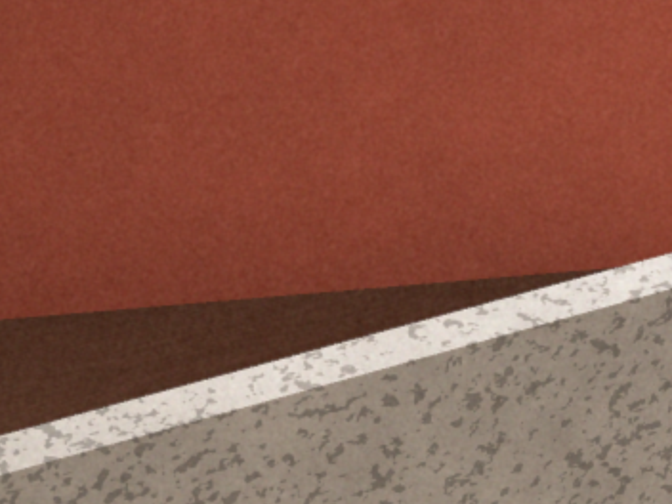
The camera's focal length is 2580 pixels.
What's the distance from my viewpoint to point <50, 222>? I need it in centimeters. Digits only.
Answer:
129.3
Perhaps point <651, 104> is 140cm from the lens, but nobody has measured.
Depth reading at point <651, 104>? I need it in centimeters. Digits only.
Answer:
130
